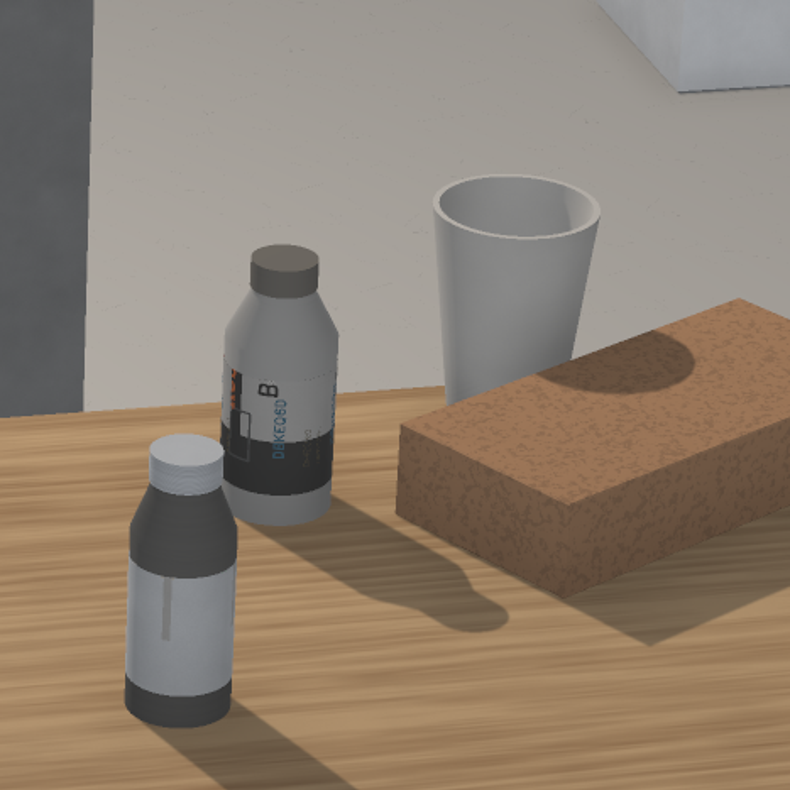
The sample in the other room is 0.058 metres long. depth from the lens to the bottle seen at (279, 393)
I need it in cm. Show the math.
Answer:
Physical size ≈ 12.6 cm
Edges: (273, 525), (285, 246)
Apparent size = √((285 - 273)² + (525 - 246)²) = 279 px
Focal length ≈ 4810 px
Distance = focal length × physical size / apparent size = 4810 × 12.6 / 279 = 217.2 cm
